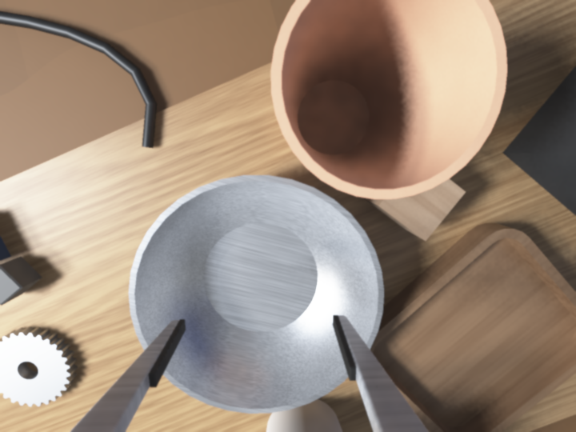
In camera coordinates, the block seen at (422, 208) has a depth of 17.1cm.
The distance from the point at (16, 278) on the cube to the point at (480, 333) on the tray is 28.7cm.
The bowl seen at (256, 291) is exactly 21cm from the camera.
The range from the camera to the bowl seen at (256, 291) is 21cm.
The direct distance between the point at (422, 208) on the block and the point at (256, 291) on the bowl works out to 11cm.
